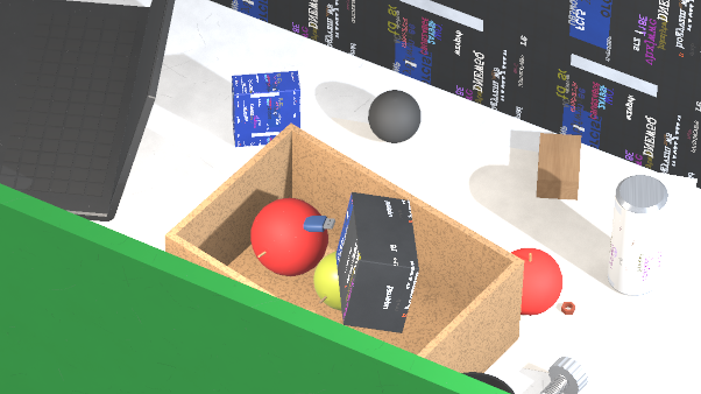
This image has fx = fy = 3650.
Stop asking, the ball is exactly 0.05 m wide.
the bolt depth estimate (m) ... 3.29
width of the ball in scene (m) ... 0.05
